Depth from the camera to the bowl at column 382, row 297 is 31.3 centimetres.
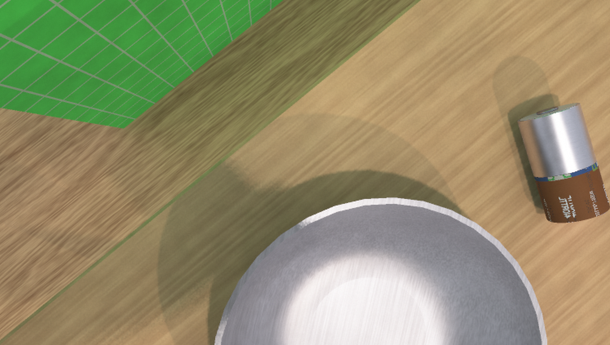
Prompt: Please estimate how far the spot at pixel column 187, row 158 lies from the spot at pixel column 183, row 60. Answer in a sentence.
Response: It comes to 26 centimetres.

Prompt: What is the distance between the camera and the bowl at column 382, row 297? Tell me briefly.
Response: Using the given value, 31.3 centimetres.

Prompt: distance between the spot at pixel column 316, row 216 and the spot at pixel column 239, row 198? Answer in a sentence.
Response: I get 6.8 centimetres.

